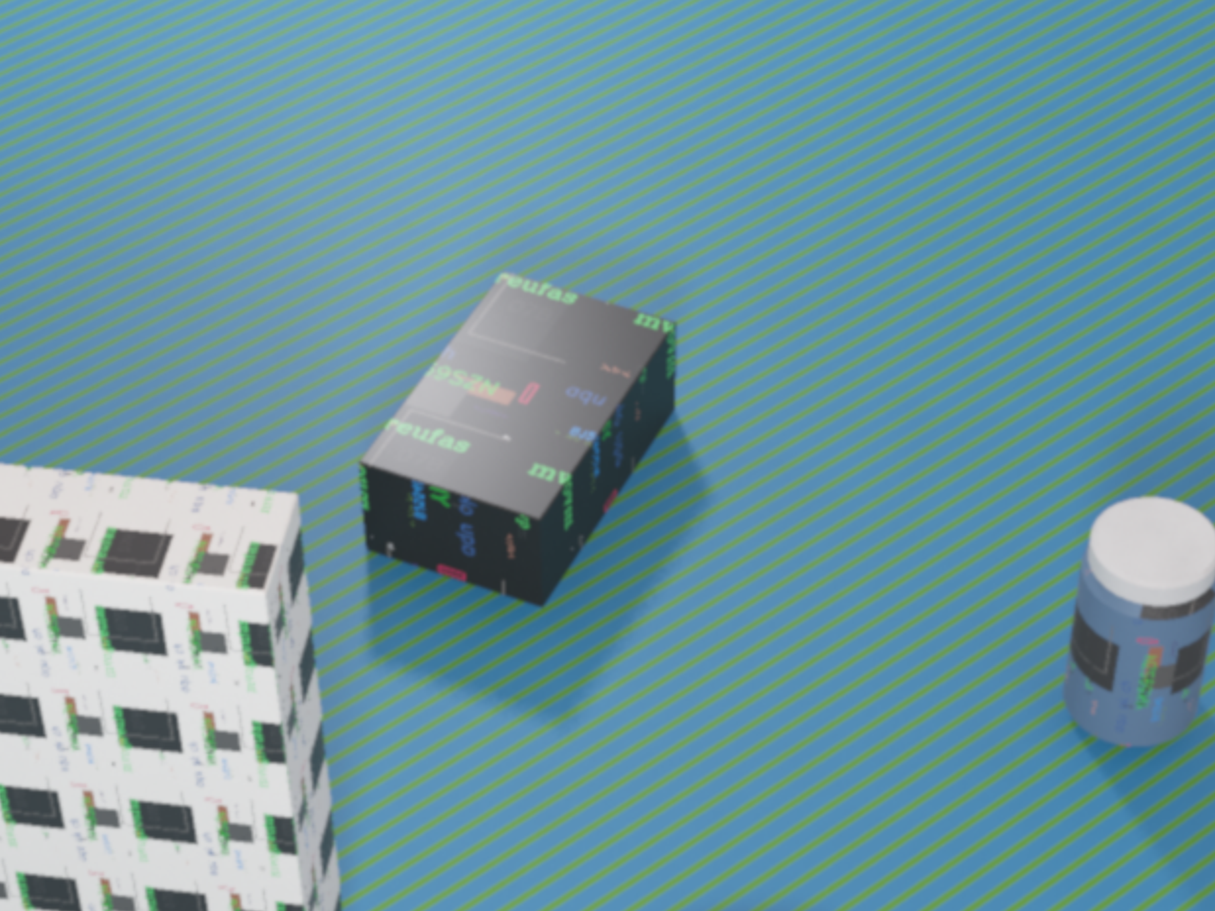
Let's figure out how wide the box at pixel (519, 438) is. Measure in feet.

0.4

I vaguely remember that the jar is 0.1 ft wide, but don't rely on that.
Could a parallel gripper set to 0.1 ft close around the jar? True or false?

false

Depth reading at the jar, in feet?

4.7

